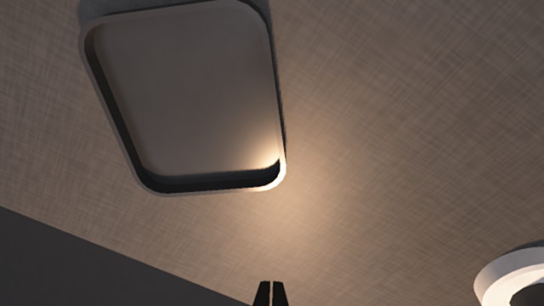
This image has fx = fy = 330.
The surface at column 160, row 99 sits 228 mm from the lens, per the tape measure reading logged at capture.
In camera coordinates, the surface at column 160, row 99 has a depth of 228 mm.
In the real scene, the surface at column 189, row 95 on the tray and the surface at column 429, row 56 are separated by 157 mm, point to point.
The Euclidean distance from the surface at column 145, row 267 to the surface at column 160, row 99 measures 1459 mm.
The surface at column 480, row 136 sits 234 mm from the camera.
